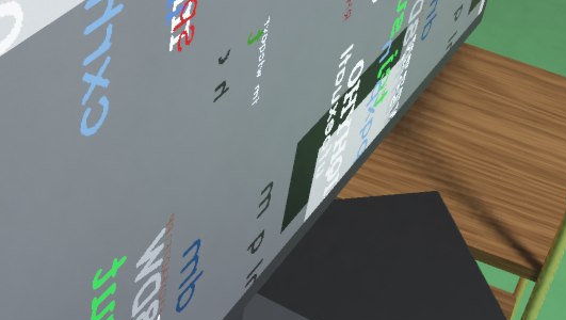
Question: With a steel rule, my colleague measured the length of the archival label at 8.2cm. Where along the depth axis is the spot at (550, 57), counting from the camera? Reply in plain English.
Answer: Somewhere near 237.3cm.

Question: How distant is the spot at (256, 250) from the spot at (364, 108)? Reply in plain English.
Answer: It comes to 8.3cm.

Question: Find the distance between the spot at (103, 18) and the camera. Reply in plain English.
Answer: Approximately 22.2cm.

